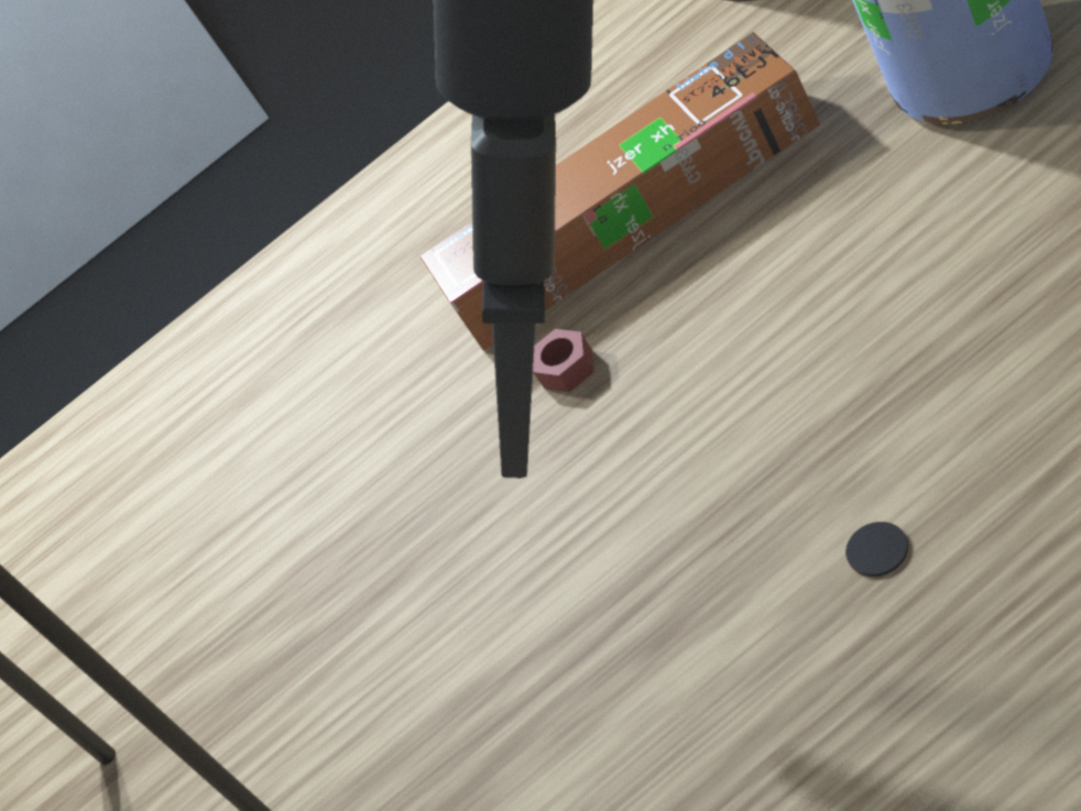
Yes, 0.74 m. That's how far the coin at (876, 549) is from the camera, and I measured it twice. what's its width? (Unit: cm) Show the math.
Depth = 74.0 cm (as stated)
Edges: (845, 549), (907, 549)
Size in the image = 907 - 845 = 62 px
Focal length: about 1870 px
Actual size = depth * size in the image / focal length = 74.0 * 62 / 1870 = 2.5 cm
